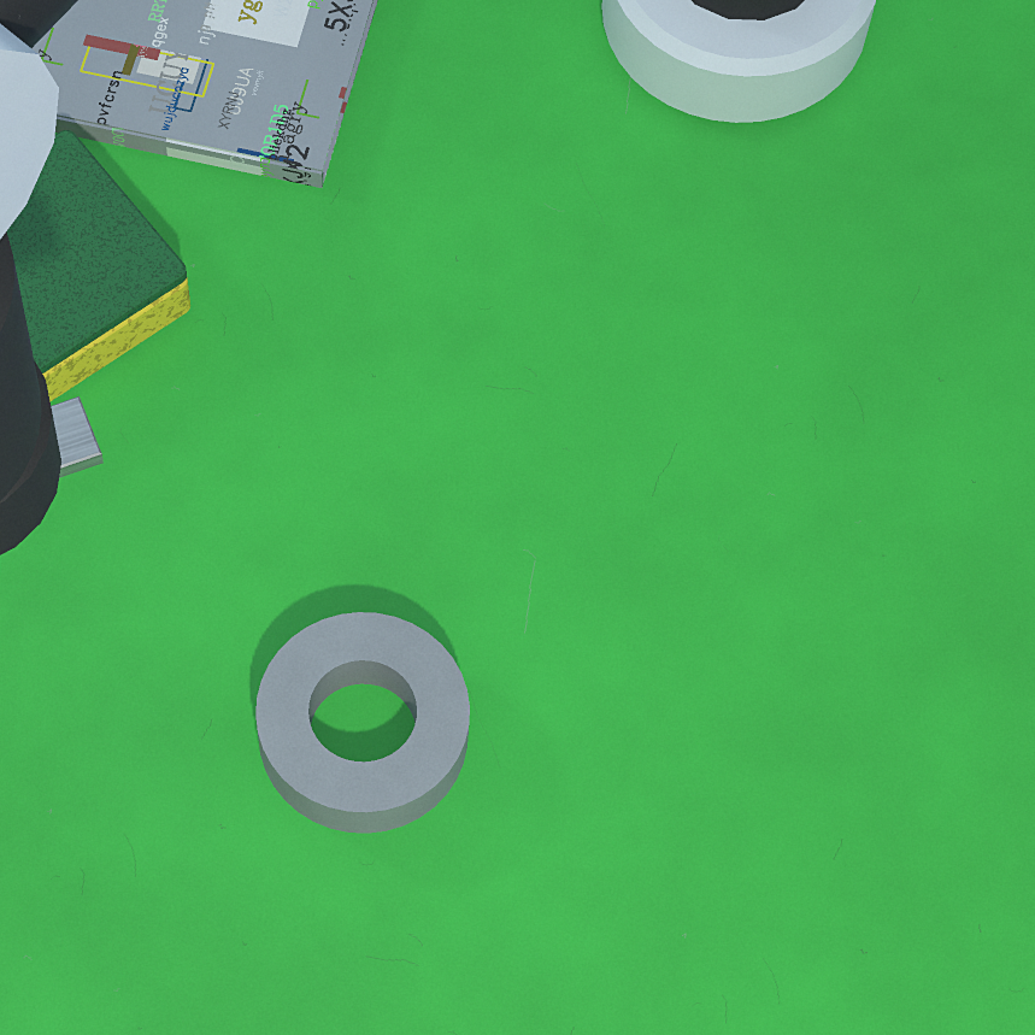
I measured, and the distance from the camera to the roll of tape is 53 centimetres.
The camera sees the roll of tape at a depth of 53 centimetres.
